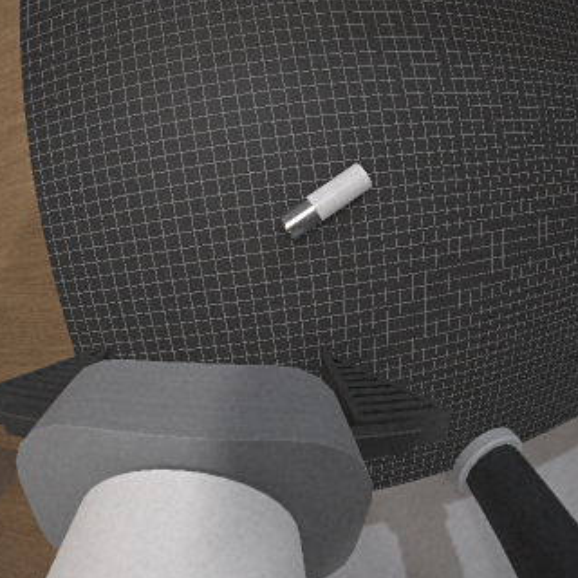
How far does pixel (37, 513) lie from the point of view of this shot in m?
0.065

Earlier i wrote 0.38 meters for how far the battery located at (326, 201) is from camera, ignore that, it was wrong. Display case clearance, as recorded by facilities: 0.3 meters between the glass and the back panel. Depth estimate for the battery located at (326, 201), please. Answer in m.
0.257

